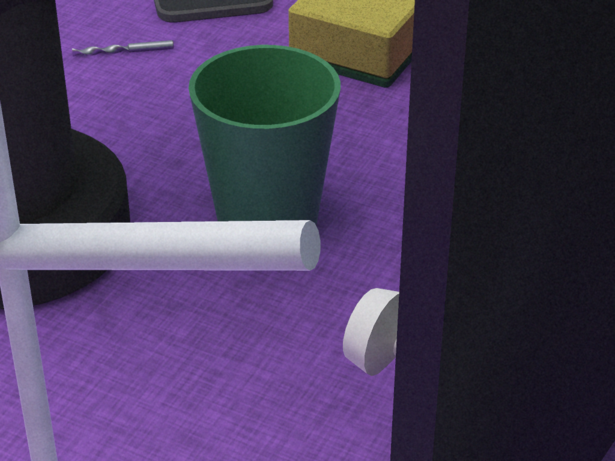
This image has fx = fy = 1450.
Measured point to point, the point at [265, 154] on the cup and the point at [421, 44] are 35.5 cm apart.
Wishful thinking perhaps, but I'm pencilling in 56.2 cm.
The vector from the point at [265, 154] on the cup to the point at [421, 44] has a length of 35.5 cm.
